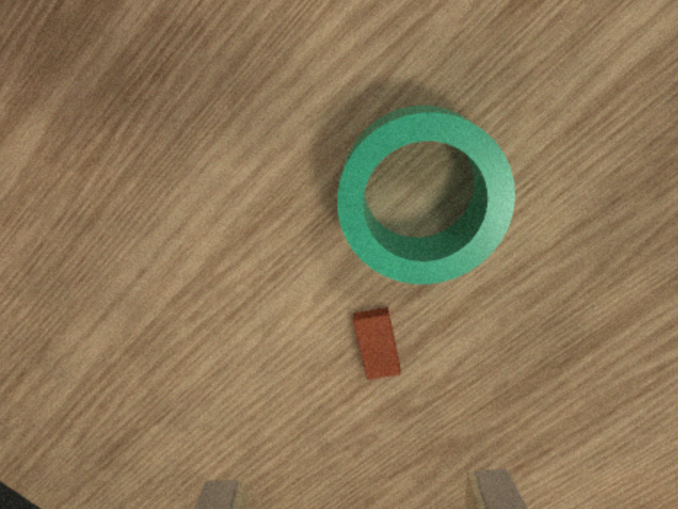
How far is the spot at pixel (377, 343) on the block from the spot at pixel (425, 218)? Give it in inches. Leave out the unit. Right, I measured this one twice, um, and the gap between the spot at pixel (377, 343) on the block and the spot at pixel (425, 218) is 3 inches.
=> 3
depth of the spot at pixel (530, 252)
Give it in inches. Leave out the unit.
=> 11
